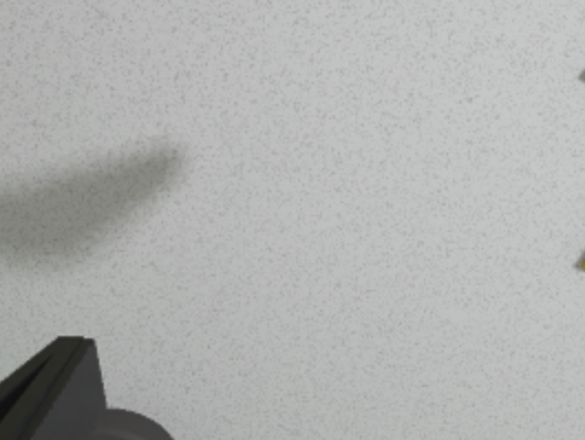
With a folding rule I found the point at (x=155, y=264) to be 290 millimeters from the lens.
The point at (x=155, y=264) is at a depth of 290 millimeters.
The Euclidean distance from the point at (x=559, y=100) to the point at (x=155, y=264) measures 195 millimeters.
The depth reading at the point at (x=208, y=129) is 256 millimeters.
